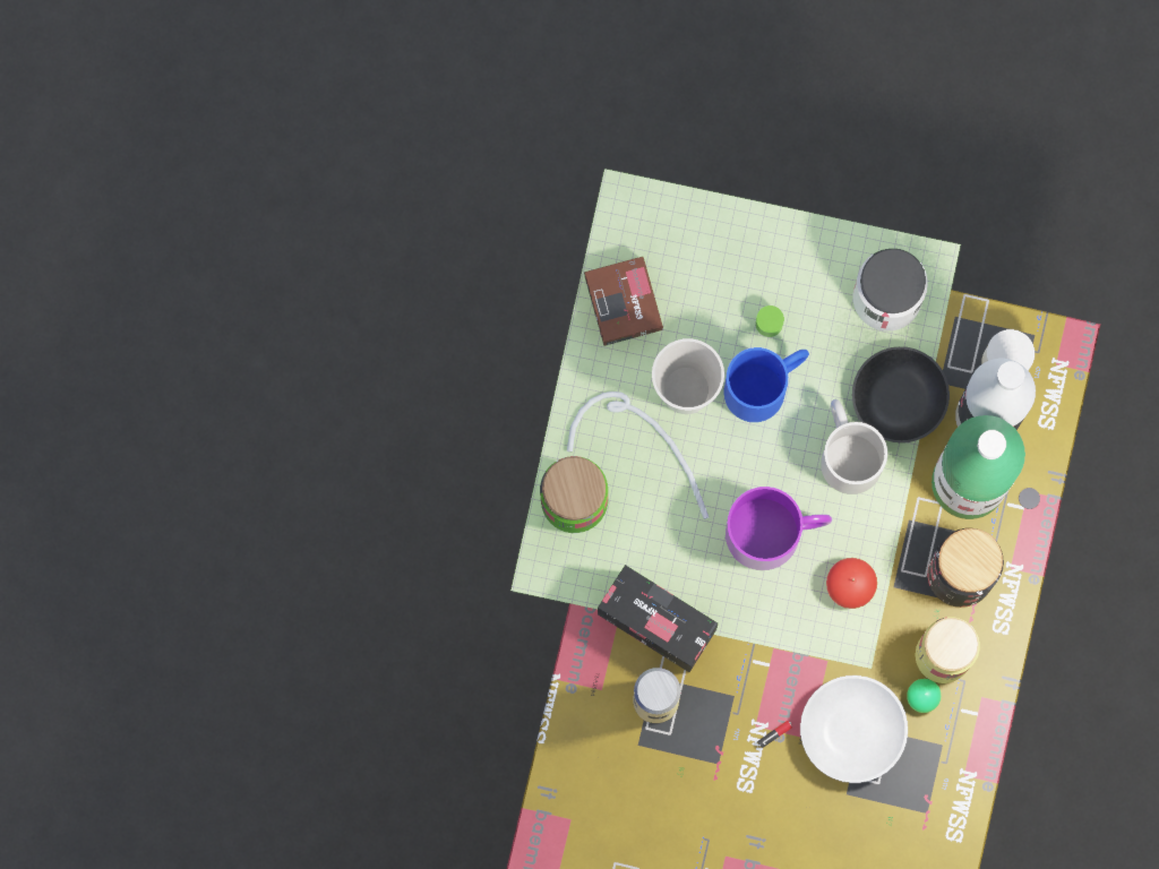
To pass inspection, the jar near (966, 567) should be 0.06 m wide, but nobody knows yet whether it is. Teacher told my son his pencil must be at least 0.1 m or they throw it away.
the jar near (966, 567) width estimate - 0.08 m
